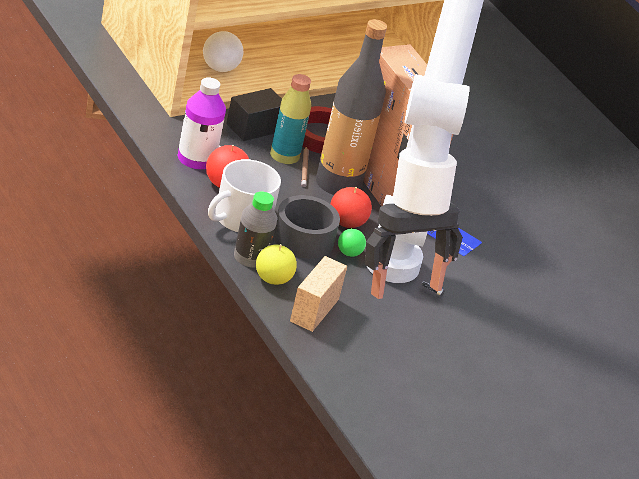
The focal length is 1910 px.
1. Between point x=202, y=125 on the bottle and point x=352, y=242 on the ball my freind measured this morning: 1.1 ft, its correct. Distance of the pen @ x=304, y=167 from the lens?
11 ft
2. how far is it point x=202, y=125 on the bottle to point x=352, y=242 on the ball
1.1 ft
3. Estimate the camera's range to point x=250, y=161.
10.6 ft
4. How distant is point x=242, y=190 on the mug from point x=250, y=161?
0.2 ft
